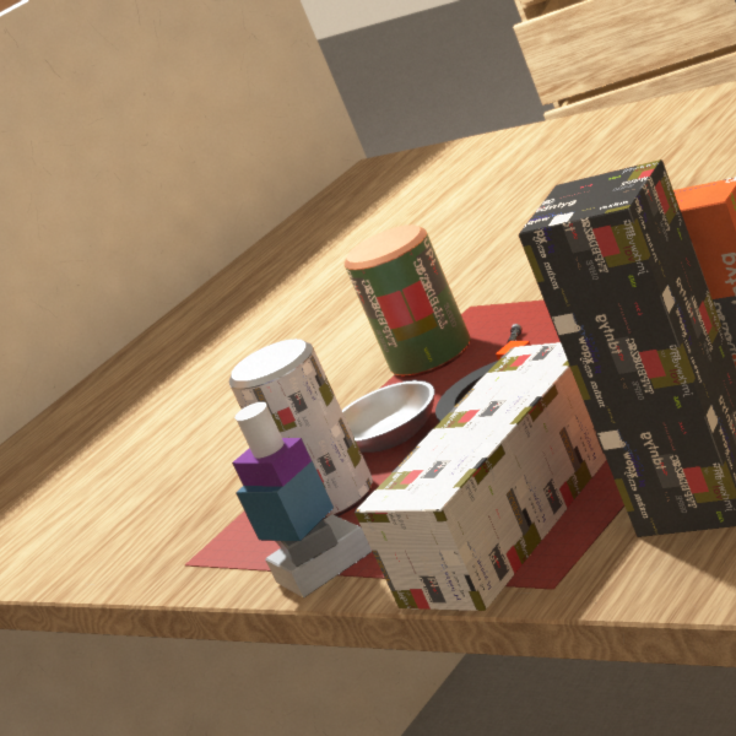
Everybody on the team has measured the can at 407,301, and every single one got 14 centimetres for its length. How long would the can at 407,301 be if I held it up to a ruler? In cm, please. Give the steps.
True span ≈ 14.0 cm (your figure)
Answer: 14.0 cm
